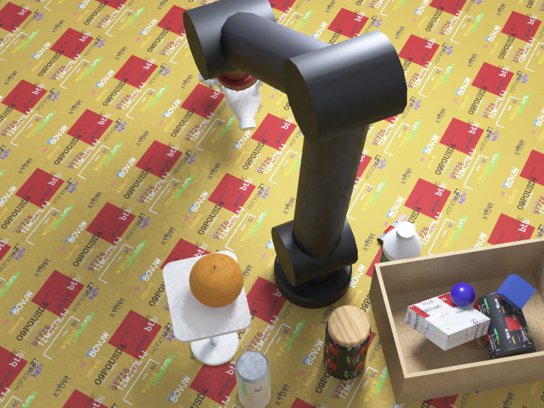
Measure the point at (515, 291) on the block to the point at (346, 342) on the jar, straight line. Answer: They're about 29.3 cm apart.
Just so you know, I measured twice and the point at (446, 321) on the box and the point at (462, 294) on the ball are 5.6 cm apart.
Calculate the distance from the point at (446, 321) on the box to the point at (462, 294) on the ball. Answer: It comes to 5.6 cm.
